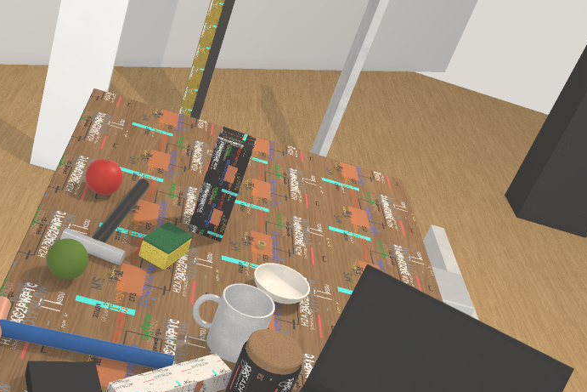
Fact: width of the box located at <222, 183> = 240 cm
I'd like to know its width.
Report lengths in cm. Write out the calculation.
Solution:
240 cm can't be right, so I'll go by the picture.
Distance: about 152.8 cm
Edge pixels: (205, 178), (238, 189)
Apparent size = sqrt((238 - 205)^2 + (189 - 178)^2) = 35 px
Focal length: about 820 px
True size = distance * apparent size / focal length = 152.8 * 35 / 820 = 6.5 cm
